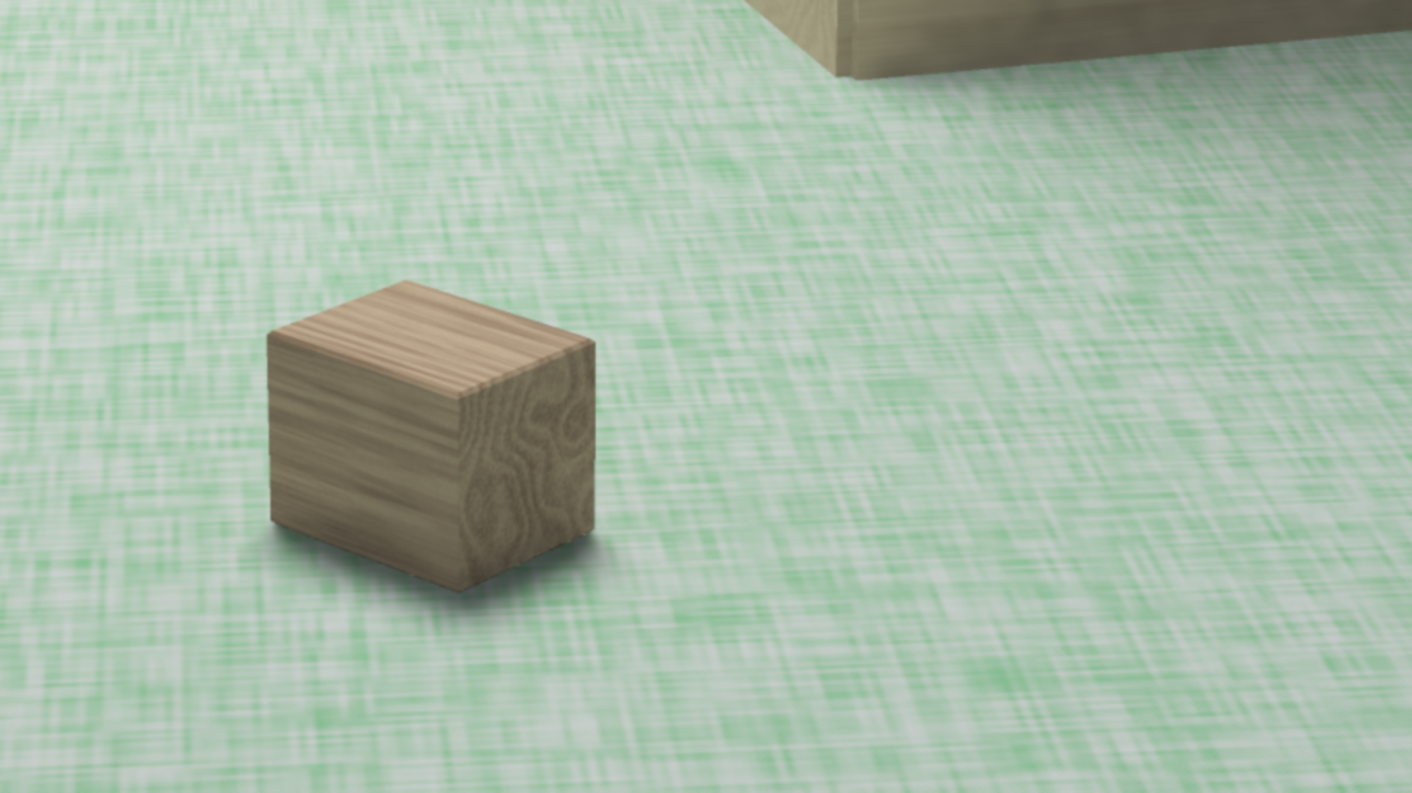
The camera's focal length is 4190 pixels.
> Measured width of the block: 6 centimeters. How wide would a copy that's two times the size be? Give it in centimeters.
12 centimeters
